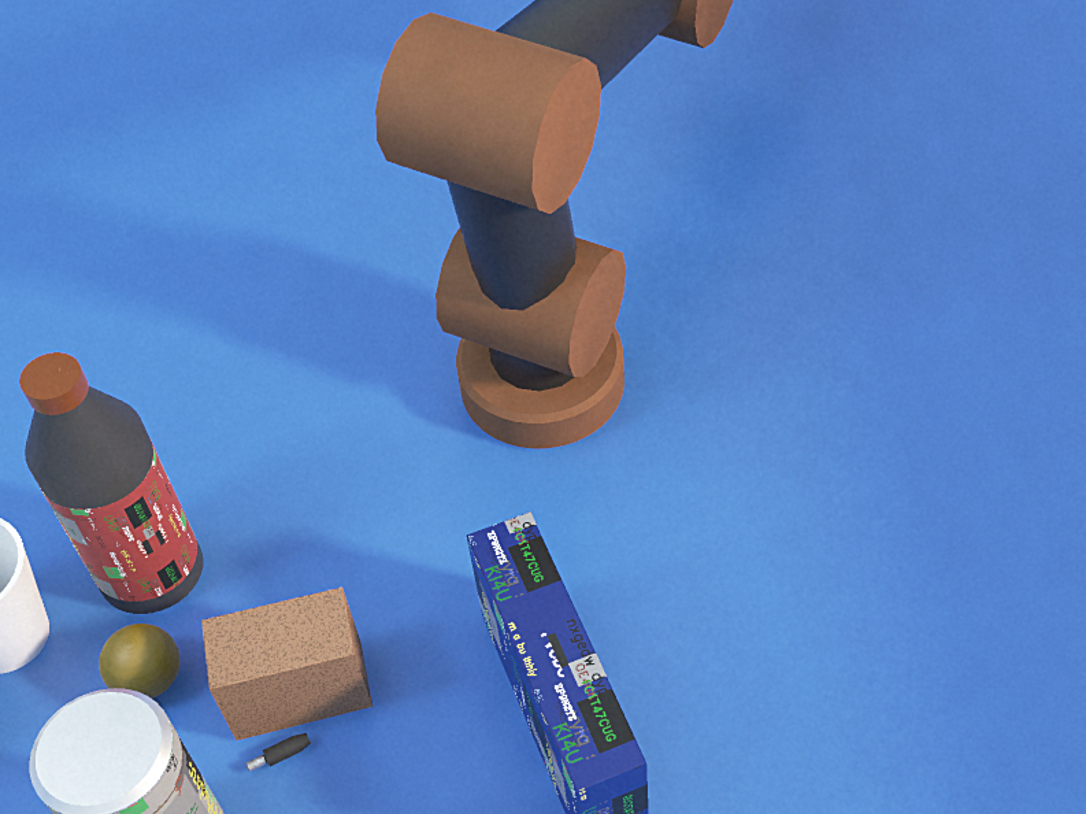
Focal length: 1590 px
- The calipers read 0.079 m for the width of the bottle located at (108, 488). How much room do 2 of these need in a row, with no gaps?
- 0.158 m
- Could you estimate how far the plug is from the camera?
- Approximately 1.152 m
